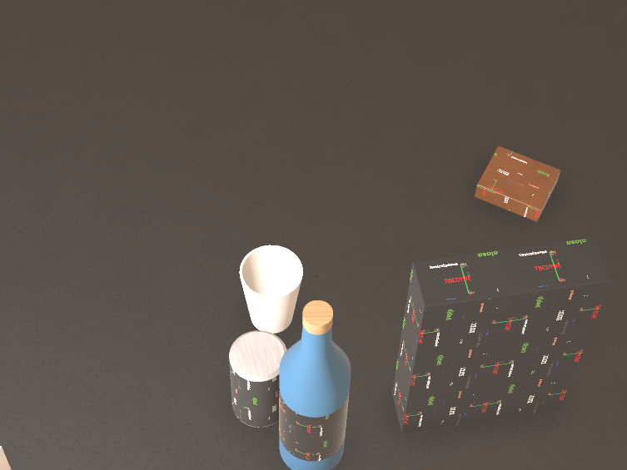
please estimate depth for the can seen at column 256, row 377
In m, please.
1.42m.
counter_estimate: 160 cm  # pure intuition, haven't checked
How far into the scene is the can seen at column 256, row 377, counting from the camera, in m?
1.42m.
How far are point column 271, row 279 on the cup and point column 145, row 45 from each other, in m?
0.47m.
